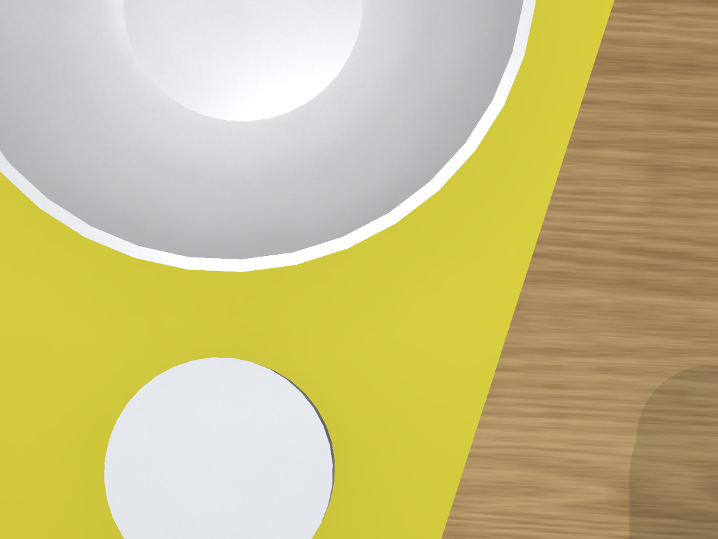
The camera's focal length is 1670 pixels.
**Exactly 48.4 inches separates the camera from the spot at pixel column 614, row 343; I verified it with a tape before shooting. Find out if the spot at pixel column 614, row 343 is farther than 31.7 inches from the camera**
yes

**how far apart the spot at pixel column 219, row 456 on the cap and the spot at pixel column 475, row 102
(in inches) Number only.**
5.6

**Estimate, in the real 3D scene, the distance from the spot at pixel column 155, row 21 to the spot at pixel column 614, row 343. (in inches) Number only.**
28.1

